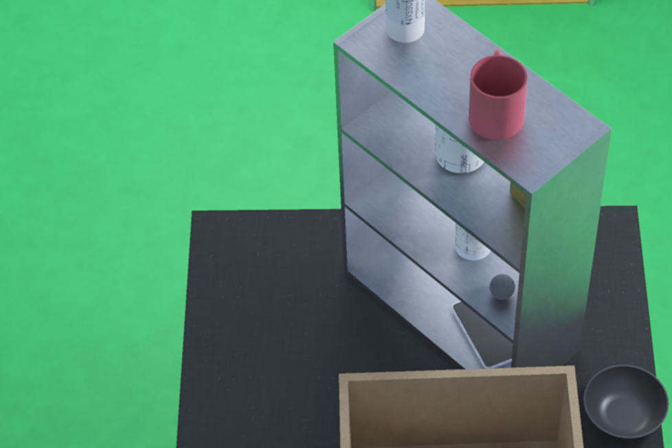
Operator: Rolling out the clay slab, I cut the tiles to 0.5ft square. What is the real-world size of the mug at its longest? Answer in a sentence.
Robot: The overall length of the mug works out to 0.4ft.
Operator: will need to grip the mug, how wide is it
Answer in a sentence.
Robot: The width of the mug is 0.3ft.
